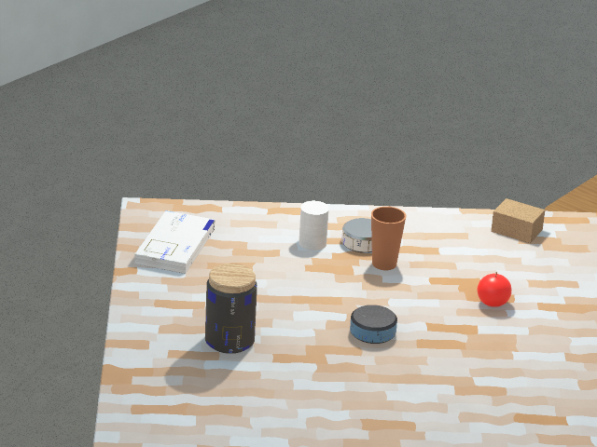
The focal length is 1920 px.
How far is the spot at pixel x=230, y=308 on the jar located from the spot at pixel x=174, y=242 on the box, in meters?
0.38 metres.
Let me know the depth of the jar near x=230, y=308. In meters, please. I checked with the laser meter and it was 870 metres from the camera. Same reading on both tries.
870 metres can't be right. It looks like about 3.37 metres.
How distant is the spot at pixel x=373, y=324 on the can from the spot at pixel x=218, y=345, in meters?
0.28 metres.
